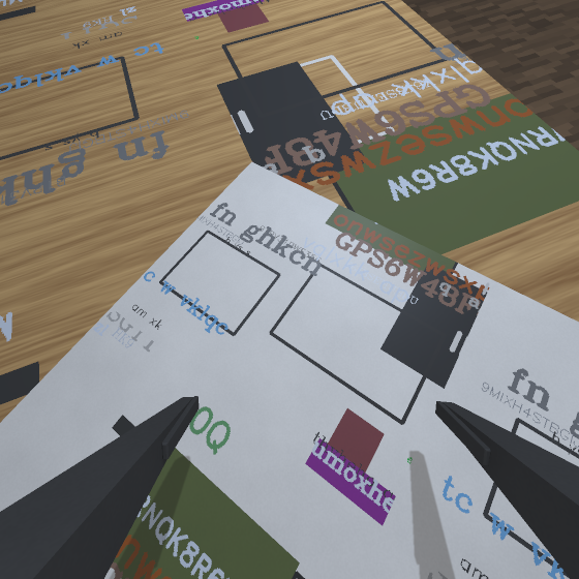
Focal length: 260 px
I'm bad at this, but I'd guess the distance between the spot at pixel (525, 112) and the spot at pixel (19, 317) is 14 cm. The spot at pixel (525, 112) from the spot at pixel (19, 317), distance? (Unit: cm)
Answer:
32.2
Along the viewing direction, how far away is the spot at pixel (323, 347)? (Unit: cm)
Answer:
12.1
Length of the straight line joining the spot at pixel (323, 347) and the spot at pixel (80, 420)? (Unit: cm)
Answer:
11
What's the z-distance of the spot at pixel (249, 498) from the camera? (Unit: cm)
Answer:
10
